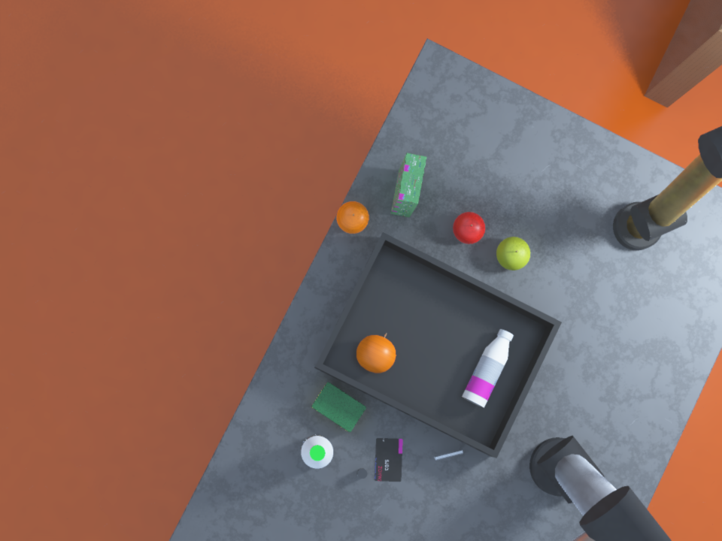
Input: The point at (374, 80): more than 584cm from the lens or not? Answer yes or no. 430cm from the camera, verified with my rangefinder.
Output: No.
